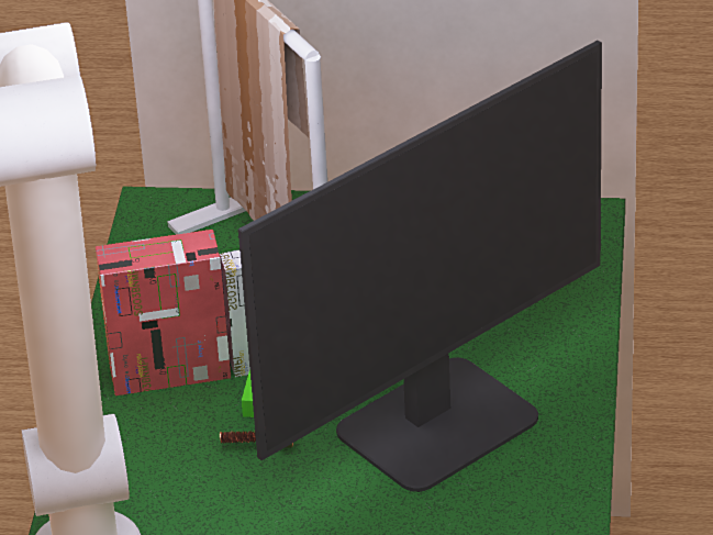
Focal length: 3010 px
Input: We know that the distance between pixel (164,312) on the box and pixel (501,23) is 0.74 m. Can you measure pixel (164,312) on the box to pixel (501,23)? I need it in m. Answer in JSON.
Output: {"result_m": 0.74}
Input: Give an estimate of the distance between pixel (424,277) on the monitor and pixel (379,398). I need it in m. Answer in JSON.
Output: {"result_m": 0.25}
